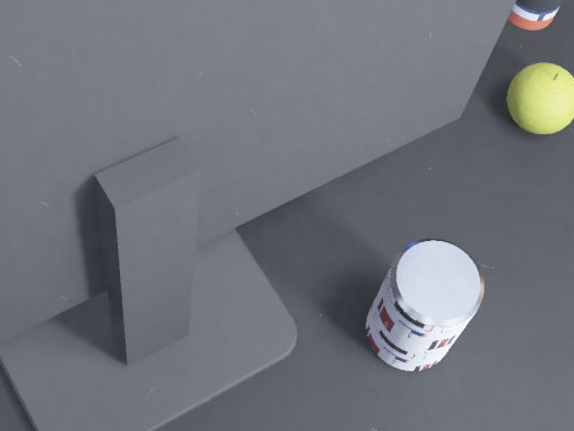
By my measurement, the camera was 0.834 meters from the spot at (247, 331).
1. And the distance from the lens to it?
Relative to the camera, the spot at (247, 331) sits at a depth of 0.834 meters.
